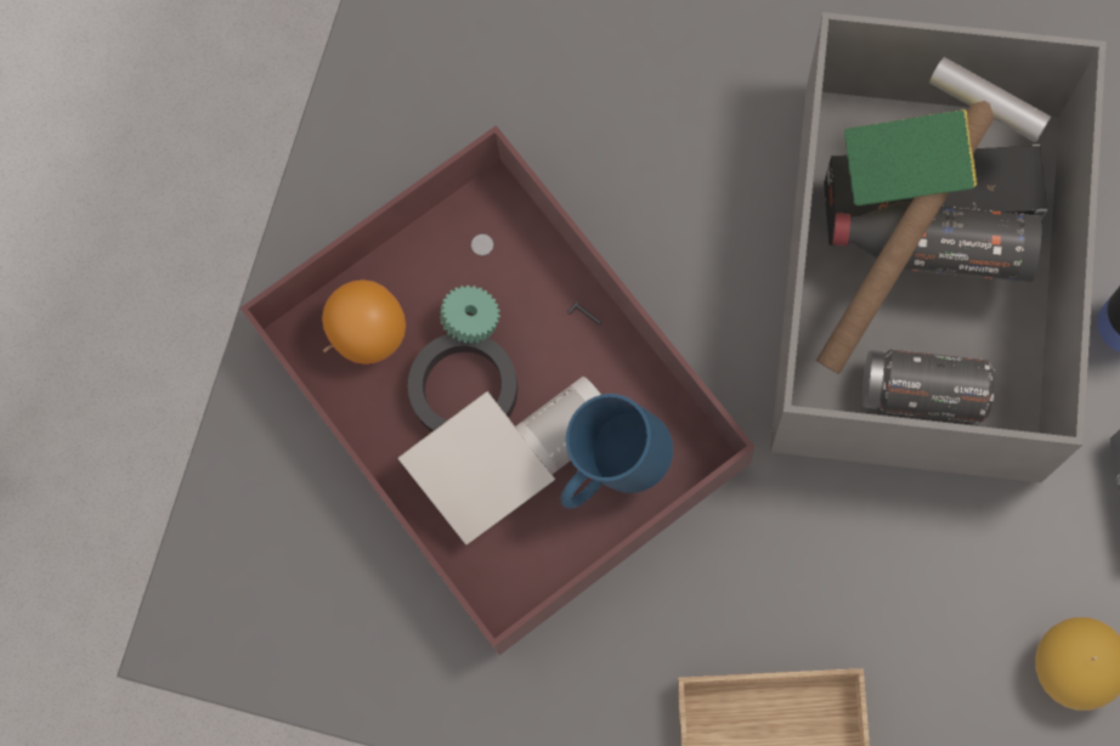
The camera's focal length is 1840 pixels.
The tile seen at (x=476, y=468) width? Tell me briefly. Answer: Roughly 0.1 m.
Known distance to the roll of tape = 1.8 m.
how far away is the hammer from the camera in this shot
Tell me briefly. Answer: The camera is 1.69 m from the hammer.
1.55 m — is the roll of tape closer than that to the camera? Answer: no
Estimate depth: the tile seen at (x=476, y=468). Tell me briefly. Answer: The camera is 1.73 m from the tile seen at (x=476, y=468).
